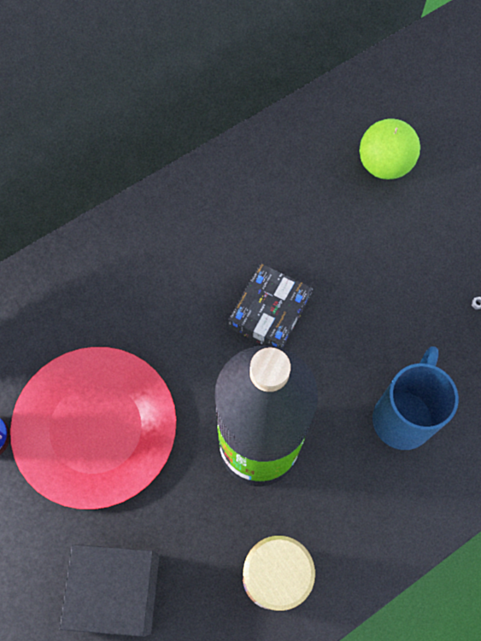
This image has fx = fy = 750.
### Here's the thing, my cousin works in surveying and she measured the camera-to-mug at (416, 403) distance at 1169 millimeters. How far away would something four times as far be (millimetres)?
4676 millimeters.

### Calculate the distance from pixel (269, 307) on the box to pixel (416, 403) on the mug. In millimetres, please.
273 millimeters.

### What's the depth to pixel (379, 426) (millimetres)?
1126 millimeters.

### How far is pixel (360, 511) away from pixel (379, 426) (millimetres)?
129 millimeters.

